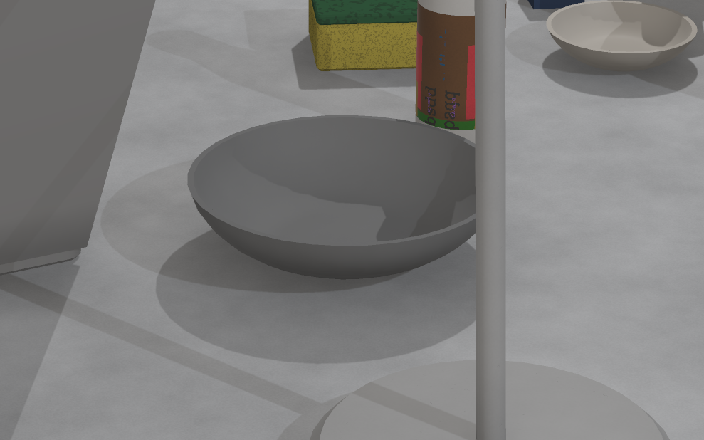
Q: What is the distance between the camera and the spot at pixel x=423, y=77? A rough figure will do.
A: 121 cm
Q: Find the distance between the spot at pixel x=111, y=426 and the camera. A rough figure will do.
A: 96 cm
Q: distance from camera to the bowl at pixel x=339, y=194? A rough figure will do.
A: 115 cm
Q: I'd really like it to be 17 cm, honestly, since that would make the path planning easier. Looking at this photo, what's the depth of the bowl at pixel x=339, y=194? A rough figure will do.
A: 115 cm
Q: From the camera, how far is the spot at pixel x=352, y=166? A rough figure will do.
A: 116 cm
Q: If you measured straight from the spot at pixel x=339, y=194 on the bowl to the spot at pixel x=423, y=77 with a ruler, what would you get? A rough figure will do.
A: 9 cm
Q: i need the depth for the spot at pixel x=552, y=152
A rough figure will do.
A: 122 cm
